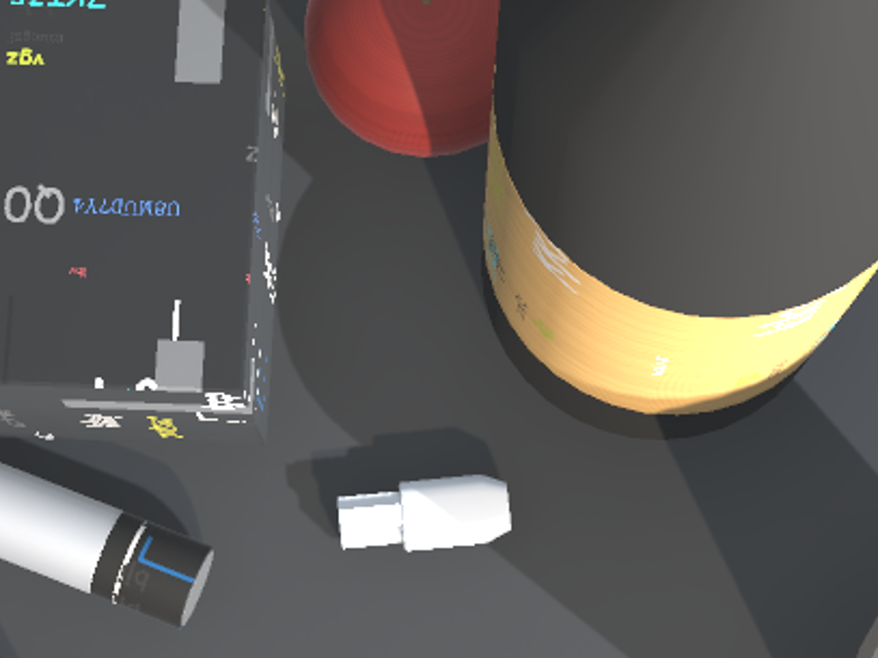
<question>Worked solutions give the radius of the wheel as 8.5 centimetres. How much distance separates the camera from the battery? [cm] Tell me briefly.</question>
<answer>The battery is at a depth of 62.6 centimetres.</answer>
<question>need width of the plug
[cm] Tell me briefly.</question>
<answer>Measured across, the plug comes to 1.5 centimetres.</answer>
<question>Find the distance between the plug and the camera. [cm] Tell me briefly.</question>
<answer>The depth of the plug is 63.7 centimetres.</answer>
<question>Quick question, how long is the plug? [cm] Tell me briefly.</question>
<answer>The longest visible dimension of the plug is 4.1 centimetres.</answer>
